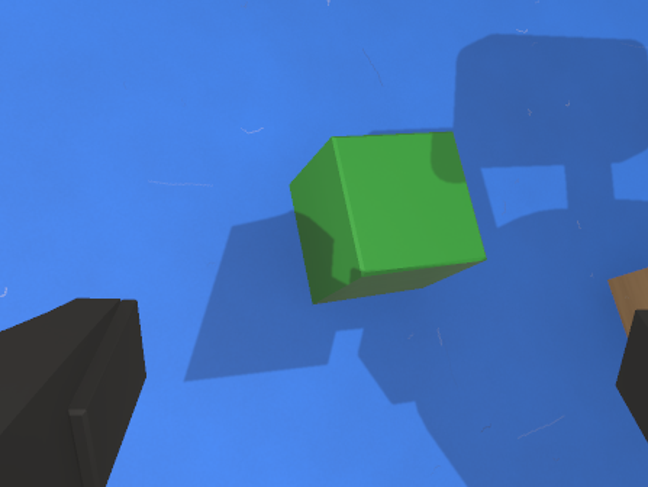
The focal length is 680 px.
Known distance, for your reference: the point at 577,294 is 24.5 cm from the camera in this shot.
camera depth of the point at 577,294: 24.5 cm
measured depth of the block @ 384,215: 18 cm
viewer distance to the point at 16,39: 19.7 cm
